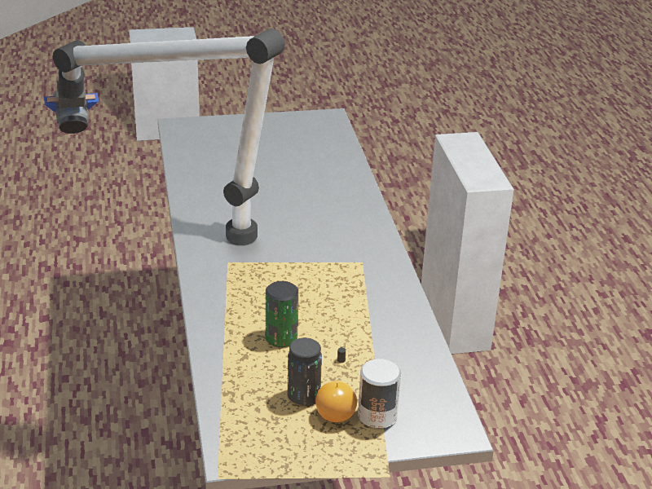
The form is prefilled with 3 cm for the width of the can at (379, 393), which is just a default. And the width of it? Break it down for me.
Depth ≈ 203.8 cm
Edges: (358, 392), (399, 395)
Apparent span = √((399 − 358)² + (395 − 392)²) = 41 px
Focal length ≈ 1130 px
Real span = depth × apparent span / focal length = 203.8 × 41 / 1130 = 7.4 cm
